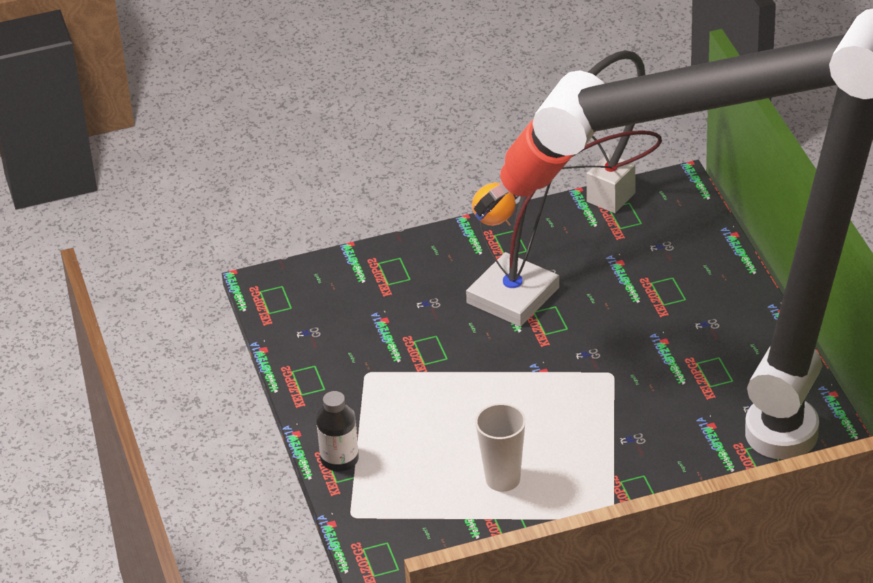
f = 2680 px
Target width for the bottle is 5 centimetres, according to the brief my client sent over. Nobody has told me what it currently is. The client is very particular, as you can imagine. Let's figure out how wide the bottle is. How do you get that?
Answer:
Depth ≈ 375.5 cm
Edges: (318, 433), (356, 429)
Apparent size = √((356 − 318)² + (433 − 429)²) = 38 px
Physical size = depth × apparent size ÷ focal length = 375.5 × 38 ÷ 2680 = 5.3 cm
